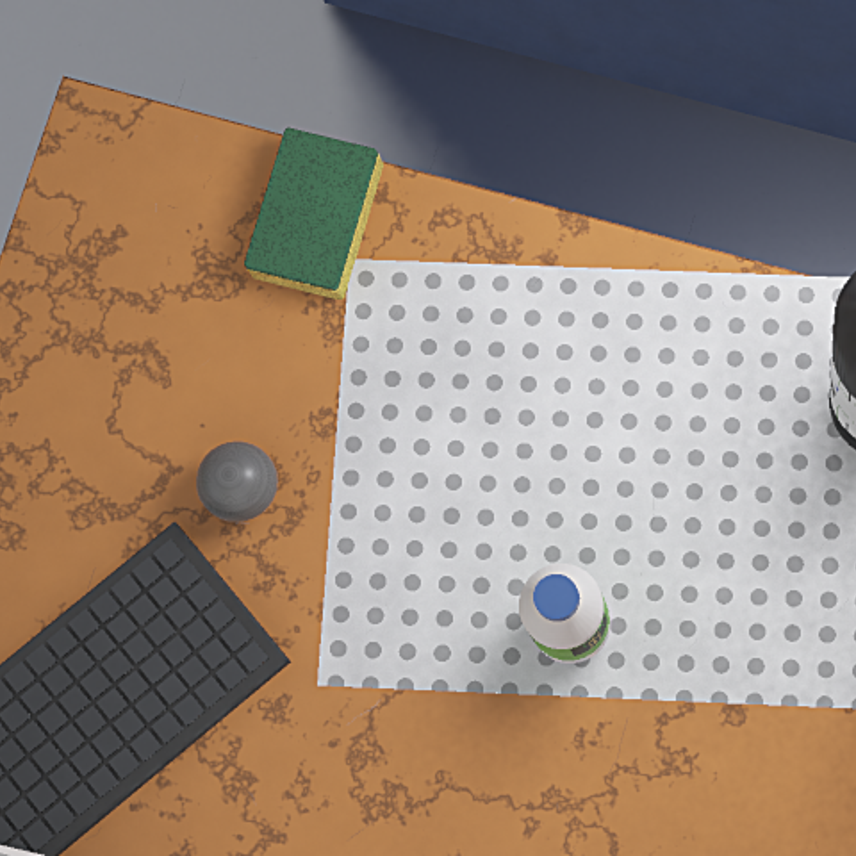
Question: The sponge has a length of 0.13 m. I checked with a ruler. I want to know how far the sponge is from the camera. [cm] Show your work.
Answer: Real size ≈ 13.0 cm (given)
Endpoints: (291, 287), (336, 139)
Size in pixels = √((336 - 291)² + (287 - 139)²) = 155 px
Focal length ≈ 2810 px
Depth = focal length × real size / size in pixels = 2810 × 13.0 / 155 = 235.7 cm
